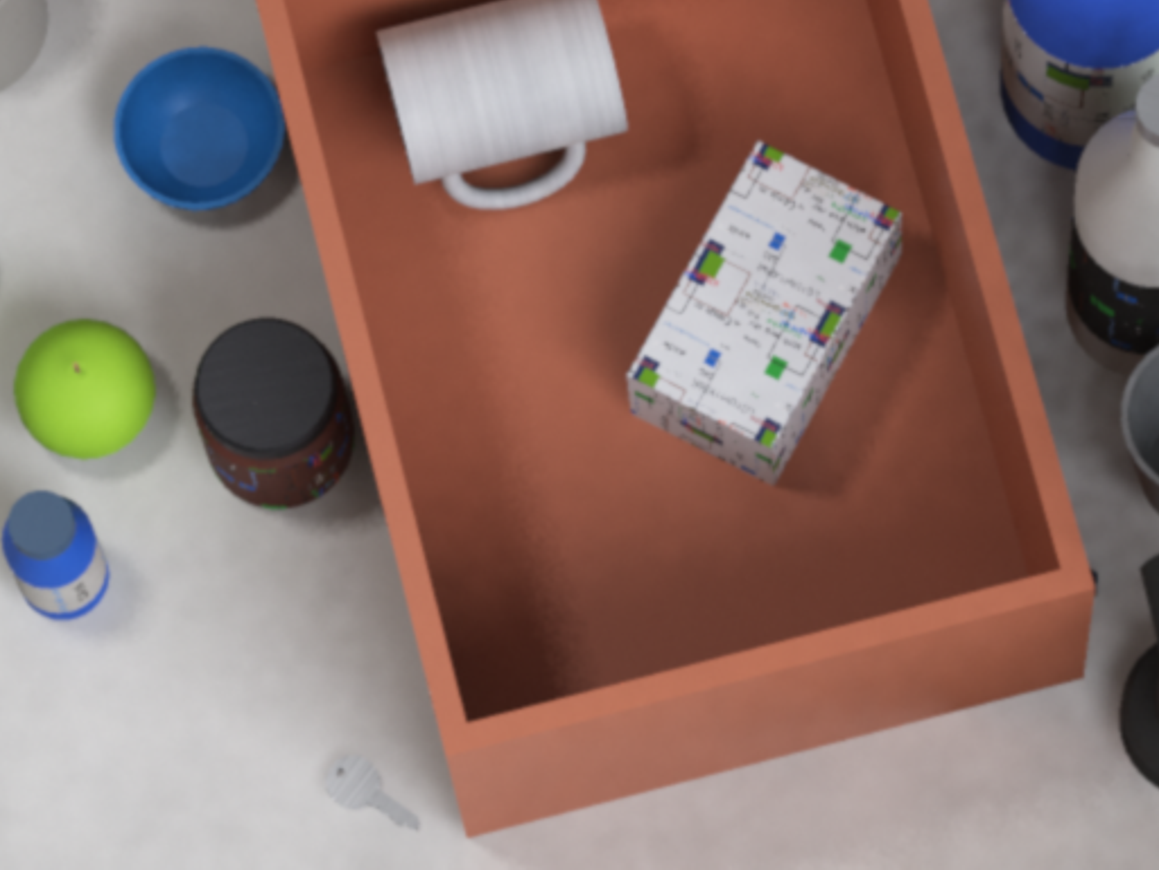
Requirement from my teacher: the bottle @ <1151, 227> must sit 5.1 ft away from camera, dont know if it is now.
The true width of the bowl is 0.3 ft.
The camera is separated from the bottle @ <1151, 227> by 10.3 ft.
